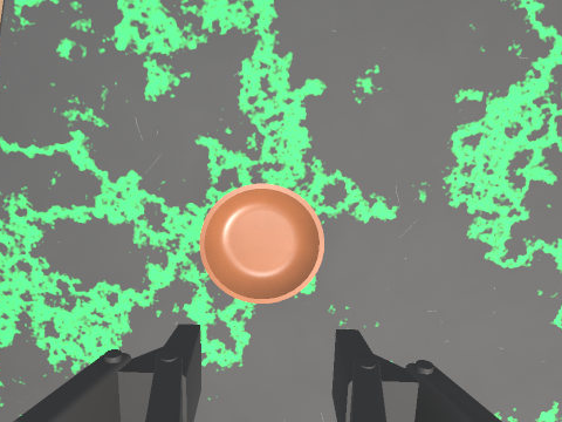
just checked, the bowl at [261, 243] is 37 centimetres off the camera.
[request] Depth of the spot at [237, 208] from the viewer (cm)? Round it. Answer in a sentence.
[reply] Along the camera's viewing axis, the spot at [237, 208] is 36 centimetres out.
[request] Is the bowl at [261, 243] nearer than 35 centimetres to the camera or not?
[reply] No.
